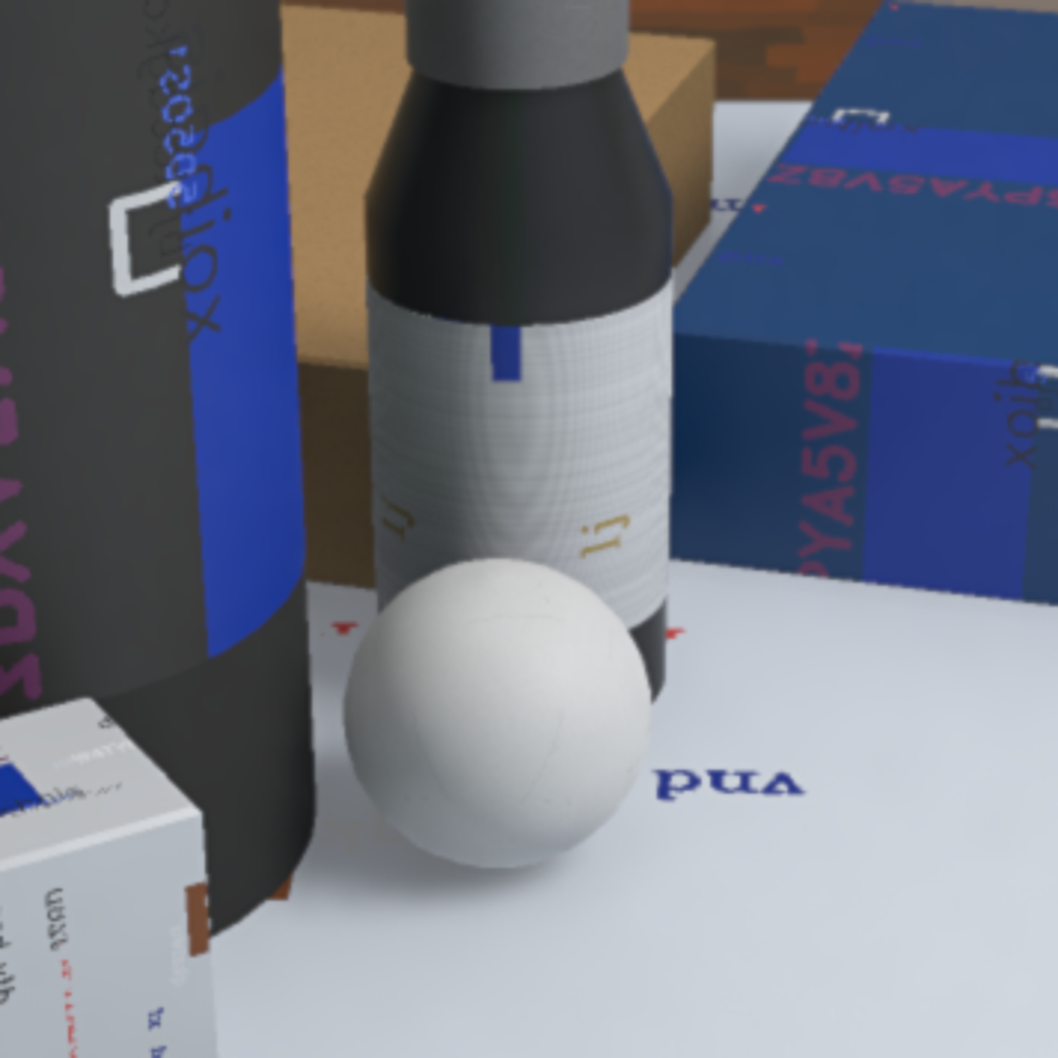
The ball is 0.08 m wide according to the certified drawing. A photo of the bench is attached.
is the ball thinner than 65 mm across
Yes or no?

No.

